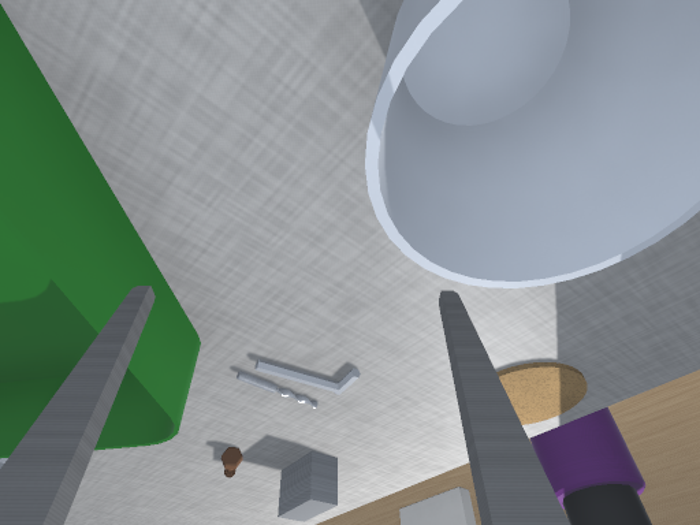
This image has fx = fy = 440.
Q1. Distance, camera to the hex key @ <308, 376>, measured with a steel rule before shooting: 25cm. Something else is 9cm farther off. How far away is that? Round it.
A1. Going by the figure you gave, it's 34cm.

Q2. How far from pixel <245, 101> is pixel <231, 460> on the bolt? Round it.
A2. It comes to 26cm.

